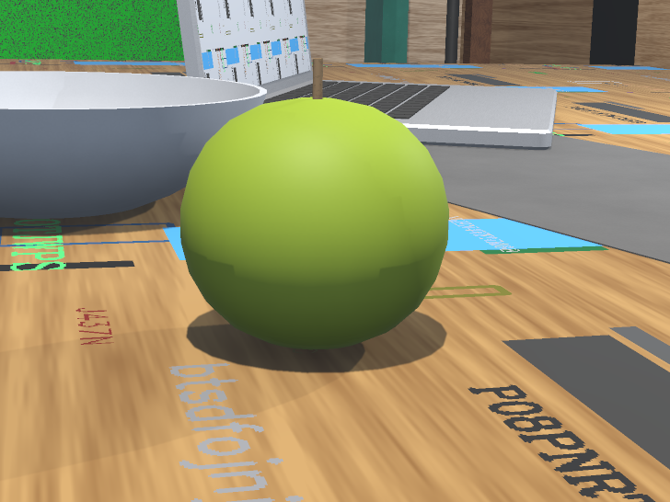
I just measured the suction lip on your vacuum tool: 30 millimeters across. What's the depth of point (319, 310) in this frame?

Approximately 277 millimeters.

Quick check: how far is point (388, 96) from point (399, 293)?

About 606 millimeters apart.

